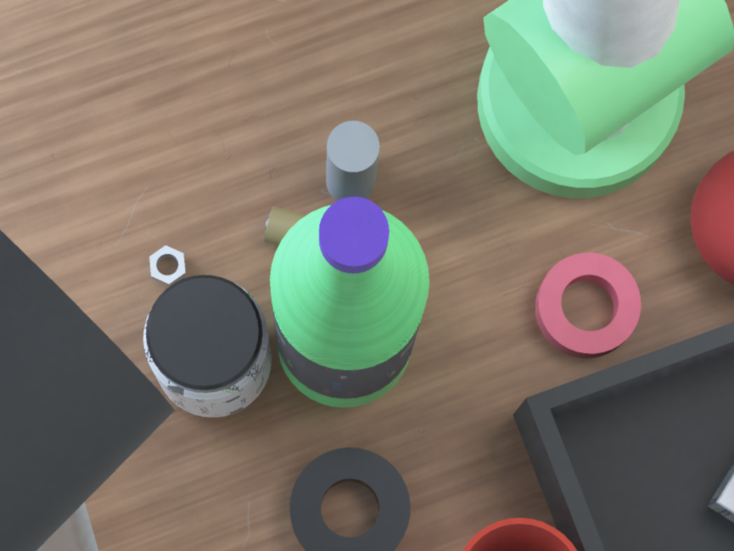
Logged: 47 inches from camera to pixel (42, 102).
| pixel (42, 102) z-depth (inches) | 47 |
